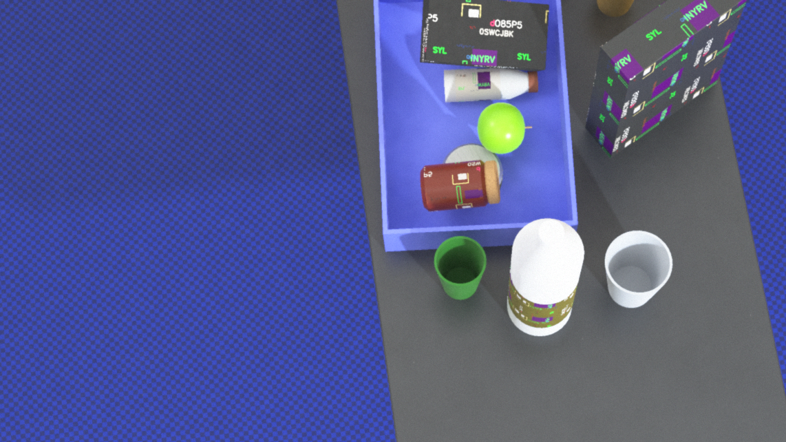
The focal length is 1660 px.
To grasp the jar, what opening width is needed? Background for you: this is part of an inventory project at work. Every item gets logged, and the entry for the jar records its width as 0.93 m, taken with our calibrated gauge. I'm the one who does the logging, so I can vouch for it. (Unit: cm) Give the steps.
0.93 m can't be right, so I'll go by the picture.
Depth ≈ 221.4 cm
Opposite edges: (457, 162), (462, 208)
Span in the image = sqrt((462 - 457)^2 + (208 - 162)^2) = 46 px
Physical span = depth * span in the image / focal length = 221.4 * 46 / 1660 = 6.1 cm
